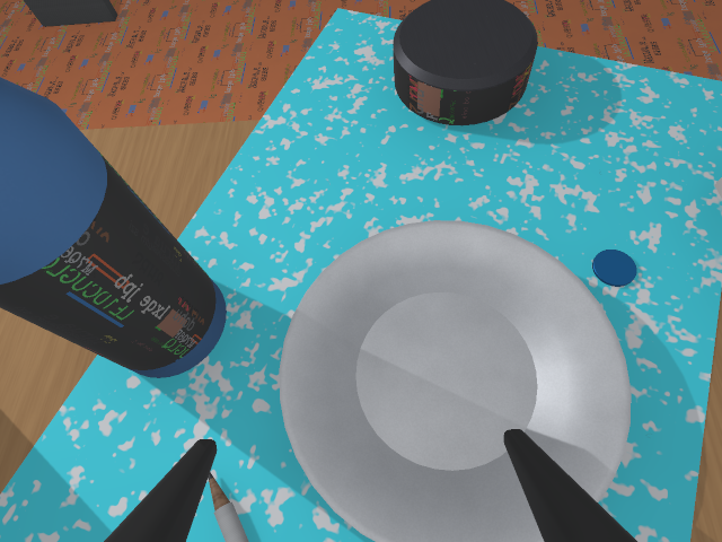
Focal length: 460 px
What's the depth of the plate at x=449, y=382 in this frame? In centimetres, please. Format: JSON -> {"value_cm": 20.9}
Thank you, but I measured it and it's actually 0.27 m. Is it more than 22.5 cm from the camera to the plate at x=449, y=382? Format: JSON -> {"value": true}
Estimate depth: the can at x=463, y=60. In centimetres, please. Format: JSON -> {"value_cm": 33.5}
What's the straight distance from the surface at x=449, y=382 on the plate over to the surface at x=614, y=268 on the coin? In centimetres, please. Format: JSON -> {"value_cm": 13.3}
